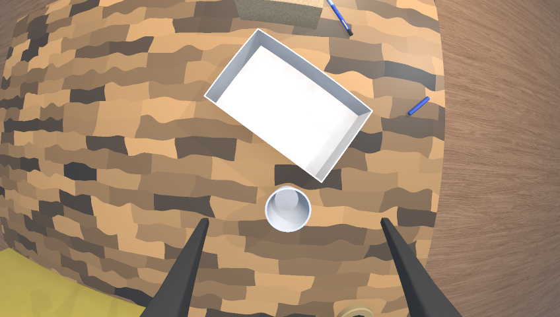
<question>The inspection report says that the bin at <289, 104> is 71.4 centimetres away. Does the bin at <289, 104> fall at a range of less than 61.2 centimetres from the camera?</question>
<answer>no</answer>
